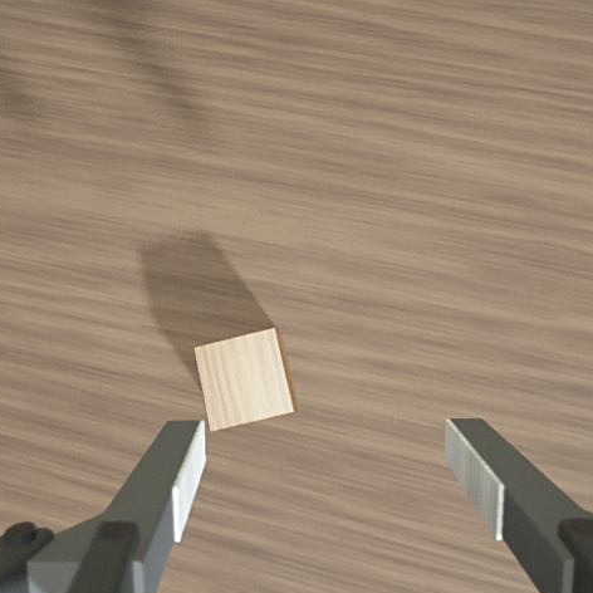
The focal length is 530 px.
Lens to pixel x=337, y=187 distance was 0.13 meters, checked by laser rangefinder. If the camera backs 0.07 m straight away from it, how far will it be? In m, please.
0.2
